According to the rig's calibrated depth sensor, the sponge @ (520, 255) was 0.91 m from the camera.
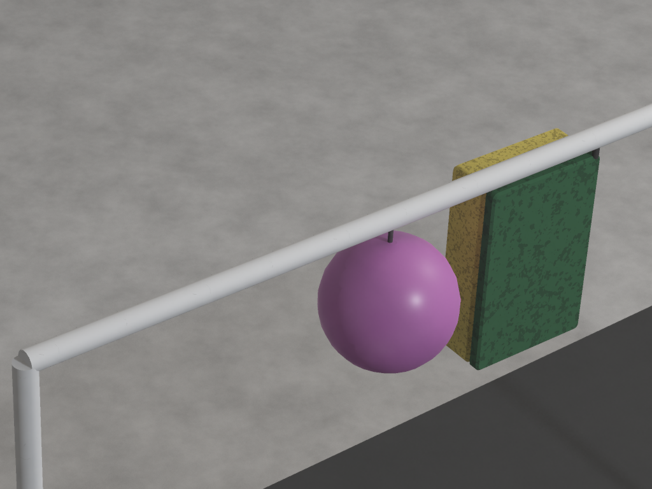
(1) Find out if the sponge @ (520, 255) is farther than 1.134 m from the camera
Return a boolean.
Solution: false
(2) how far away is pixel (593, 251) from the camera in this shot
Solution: 2.559 m
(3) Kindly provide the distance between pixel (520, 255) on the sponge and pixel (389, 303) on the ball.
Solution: 0.092 m
